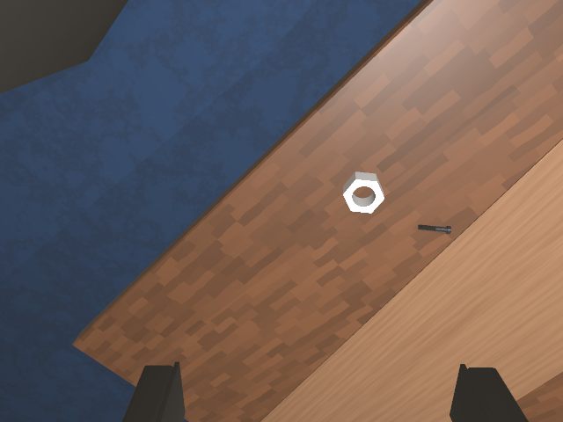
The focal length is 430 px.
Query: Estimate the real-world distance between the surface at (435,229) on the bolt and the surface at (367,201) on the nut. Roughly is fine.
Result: 7 cm
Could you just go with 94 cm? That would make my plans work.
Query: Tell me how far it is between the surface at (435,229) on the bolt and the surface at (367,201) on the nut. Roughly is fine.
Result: 7 cm
